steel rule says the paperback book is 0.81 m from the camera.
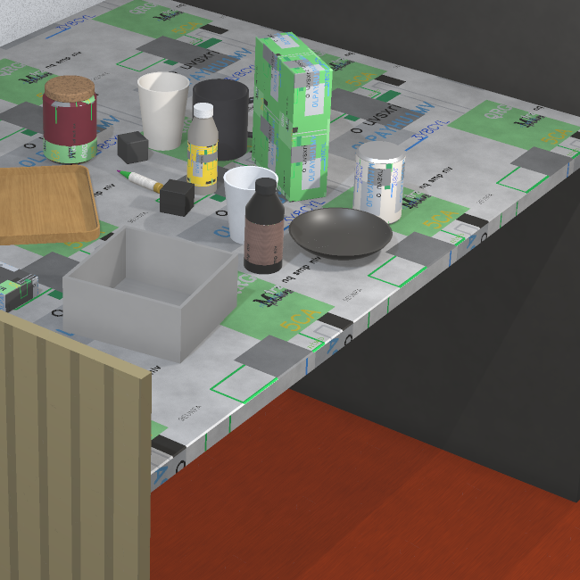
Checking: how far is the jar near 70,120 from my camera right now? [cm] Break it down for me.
Real span ≈ 14.1 cm
Edge pixels: (70, 75), (70, 164)
Apparent span = 164 − 75 = 89 px
Focal length ≈ 1980 px
Distance from the camera = focal length × real span ÷ apparent span = 1980 × 14.1 ÷ 89 = 313.7 cm
